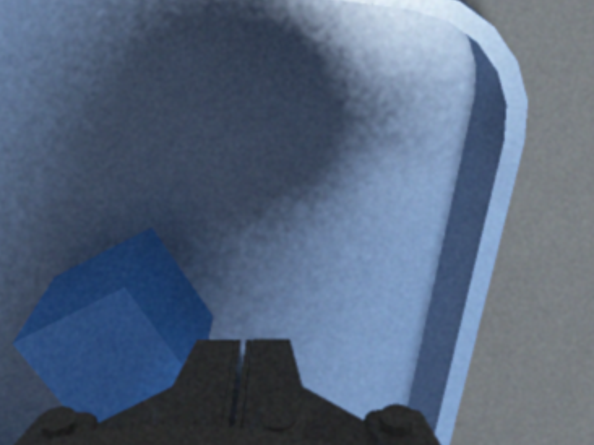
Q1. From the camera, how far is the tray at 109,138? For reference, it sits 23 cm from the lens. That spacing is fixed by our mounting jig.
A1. 23 cm

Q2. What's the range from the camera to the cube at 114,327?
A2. 21 cm

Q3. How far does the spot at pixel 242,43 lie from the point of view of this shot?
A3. 22 cm

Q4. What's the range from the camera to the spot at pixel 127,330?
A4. 21 cm

